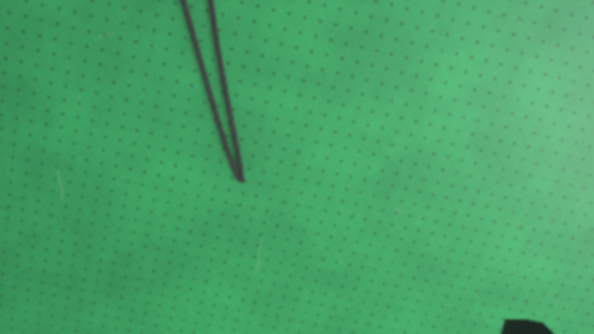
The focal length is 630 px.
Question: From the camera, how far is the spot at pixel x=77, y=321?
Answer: 43.9 centimeters

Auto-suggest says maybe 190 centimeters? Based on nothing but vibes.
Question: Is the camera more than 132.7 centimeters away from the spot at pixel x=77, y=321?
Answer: No

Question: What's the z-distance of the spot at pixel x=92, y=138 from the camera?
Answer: 38 centimeters

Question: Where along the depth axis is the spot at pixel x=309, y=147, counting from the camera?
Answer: 38.9 centimeters

